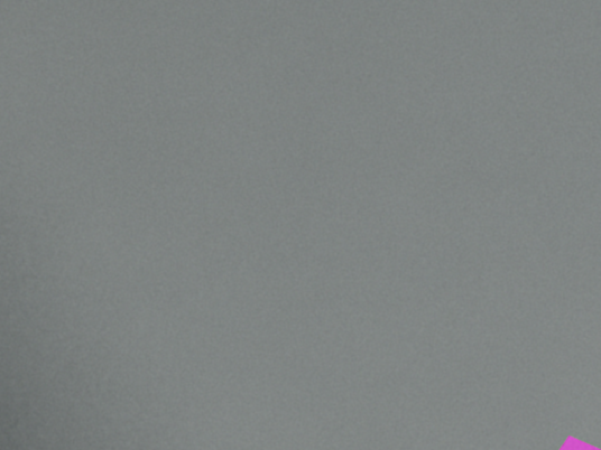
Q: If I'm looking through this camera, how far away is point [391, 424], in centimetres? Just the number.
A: 244
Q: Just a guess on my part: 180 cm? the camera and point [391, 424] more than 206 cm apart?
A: Yes.
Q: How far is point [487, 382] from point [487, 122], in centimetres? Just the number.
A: 13
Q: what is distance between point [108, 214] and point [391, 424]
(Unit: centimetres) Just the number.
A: 16
